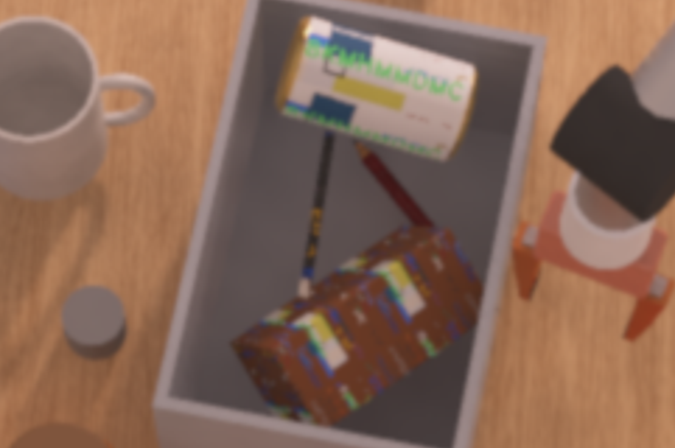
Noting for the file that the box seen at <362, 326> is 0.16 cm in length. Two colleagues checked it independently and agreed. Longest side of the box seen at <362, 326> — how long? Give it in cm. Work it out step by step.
0.16 cm can't be right, so I'll go by the picture.
Depth ≈ 233.0 cm
Endpoints: (261, 397), (465, 258)
Span in pixels = √((465 − 261)² + (397 − 258)²) = 247 px
Focal length ≈ 3550 px
Real span = depth × span in pixels ÷ focal length = 233.0 × 247 ÷ 3550 = 16.2 cm
